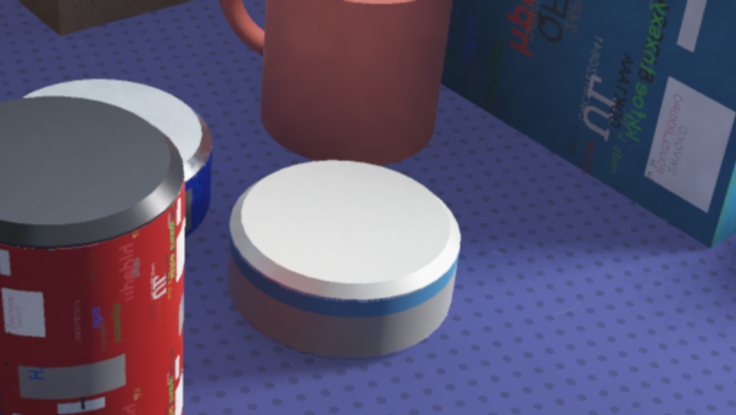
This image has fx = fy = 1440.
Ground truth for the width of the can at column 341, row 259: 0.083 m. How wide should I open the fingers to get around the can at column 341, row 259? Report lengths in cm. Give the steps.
Physical size ≈ 8.3 cm (your figure)
There's nothing to calculate: the width is 8.3 cm.
